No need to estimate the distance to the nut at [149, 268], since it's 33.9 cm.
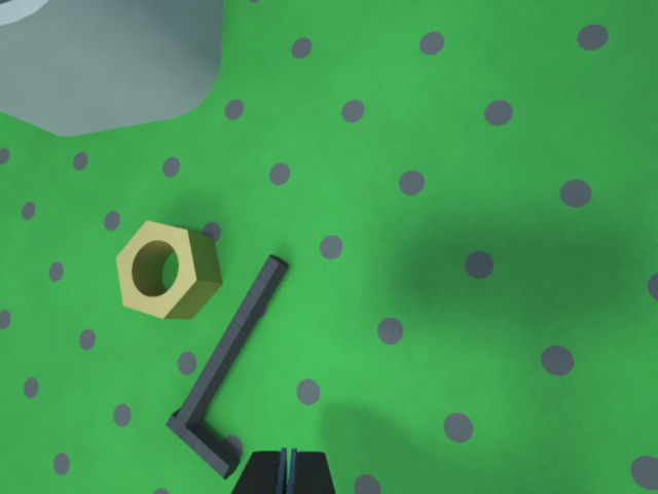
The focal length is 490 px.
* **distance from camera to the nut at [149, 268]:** 33.9 cm
